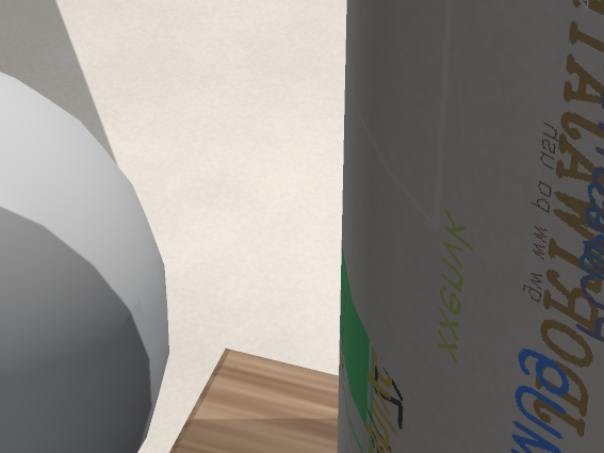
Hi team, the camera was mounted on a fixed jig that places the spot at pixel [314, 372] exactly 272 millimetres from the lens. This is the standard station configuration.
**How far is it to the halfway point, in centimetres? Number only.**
13.6

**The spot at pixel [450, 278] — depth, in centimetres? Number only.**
16.2

